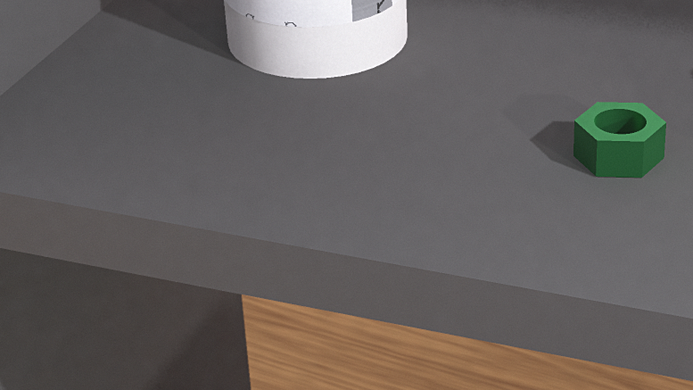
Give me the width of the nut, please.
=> 2.2 centimeters
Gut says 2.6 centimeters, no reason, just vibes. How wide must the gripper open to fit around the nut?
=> 2.2 centimeters
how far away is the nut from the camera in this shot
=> 41.7 centimeters
